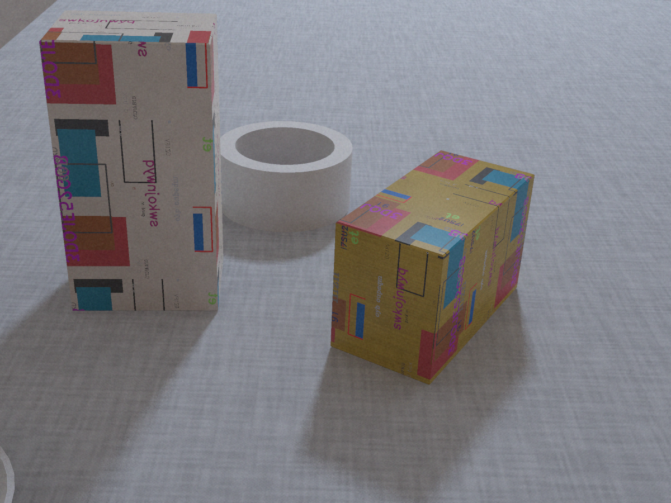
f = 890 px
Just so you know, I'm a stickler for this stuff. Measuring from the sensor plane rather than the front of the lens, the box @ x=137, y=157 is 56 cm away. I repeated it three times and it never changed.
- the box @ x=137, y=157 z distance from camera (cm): 56
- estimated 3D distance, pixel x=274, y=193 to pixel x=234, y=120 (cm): 26
